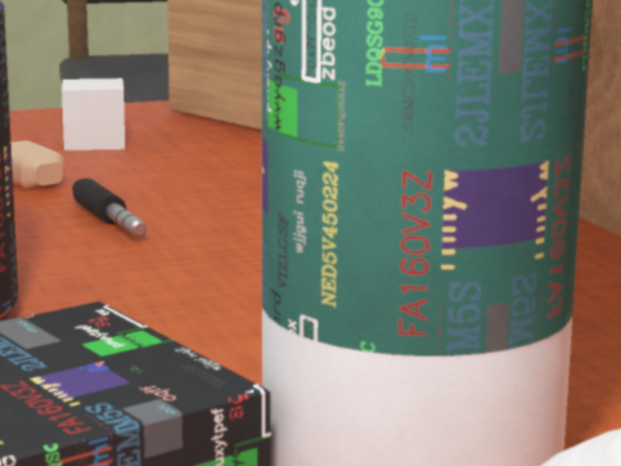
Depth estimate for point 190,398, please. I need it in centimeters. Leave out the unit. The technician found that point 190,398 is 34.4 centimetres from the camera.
34.4
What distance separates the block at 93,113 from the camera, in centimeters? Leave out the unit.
70.6
